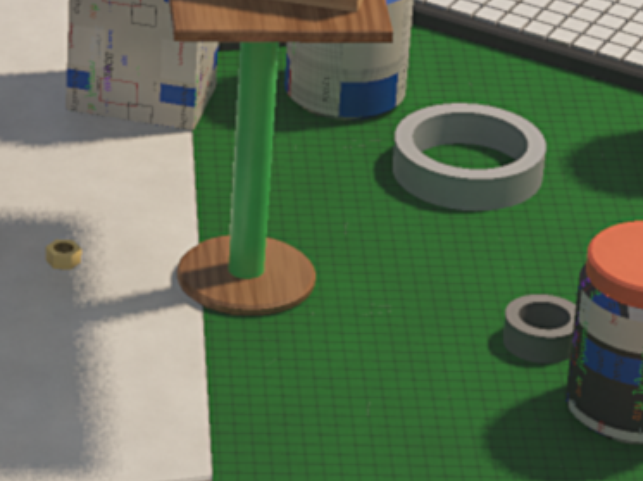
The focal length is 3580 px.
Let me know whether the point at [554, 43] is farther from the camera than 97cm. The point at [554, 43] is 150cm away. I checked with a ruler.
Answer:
yep
